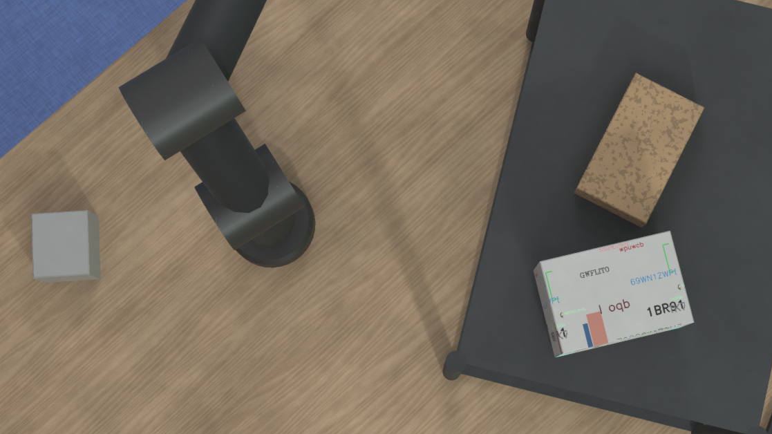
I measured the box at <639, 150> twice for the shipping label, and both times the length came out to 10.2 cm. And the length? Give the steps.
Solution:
Physical span = 10.2 cm (as stated)
There's nothing to calculate: the length is 10.2 cm.
